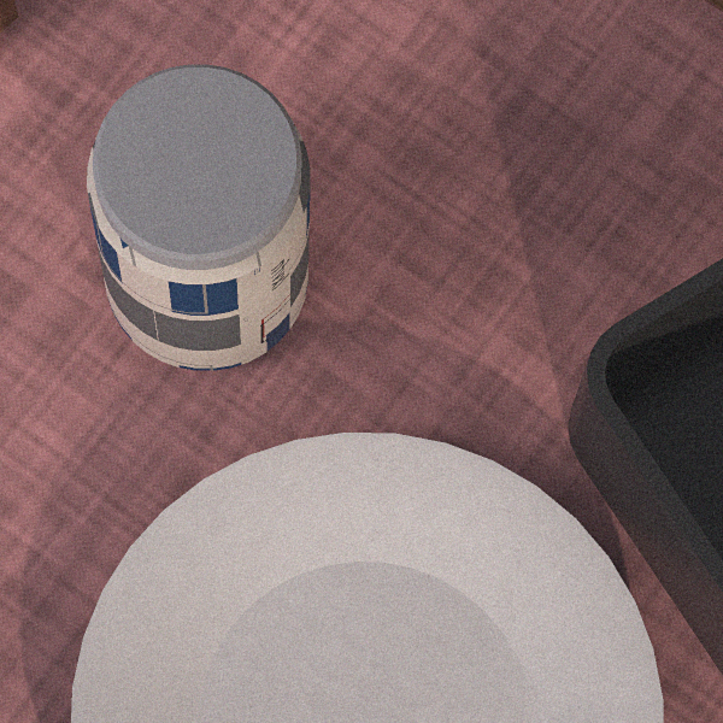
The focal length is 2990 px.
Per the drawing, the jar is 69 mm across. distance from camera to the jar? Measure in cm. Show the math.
True span ≈ 6.9 cm, as given
Endpoints: (92, 217), (309, 217)
Span in pixels = 309 − 92 = 217 px
Depth = focal length × true span / span in pixels = 2990 × 6.9 / 217 = 95.1 cm
